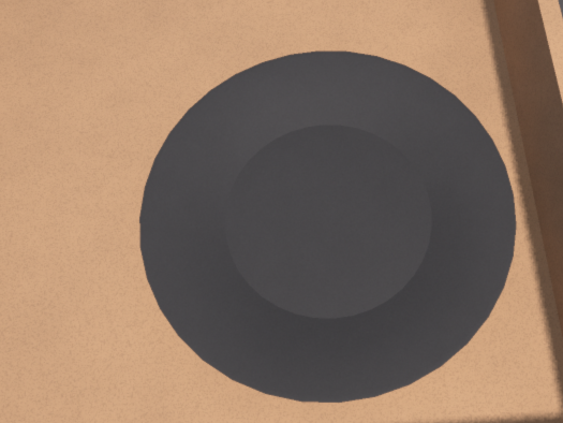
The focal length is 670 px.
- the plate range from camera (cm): 37.8
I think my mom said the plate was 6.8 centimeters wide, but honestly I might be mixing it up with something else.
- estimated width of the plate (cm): 20.5
